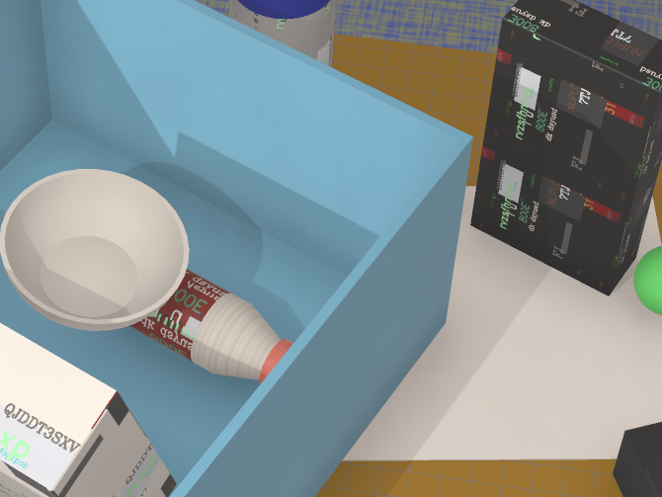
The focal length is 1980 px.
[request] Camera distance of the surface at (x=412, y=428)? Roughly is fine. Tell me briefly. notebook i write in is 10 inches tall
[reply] Roughly 46 inches from the viewpoint.
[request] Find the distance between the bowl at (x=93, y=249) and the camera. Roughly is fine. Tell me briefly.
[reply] Maybe 46 inches.
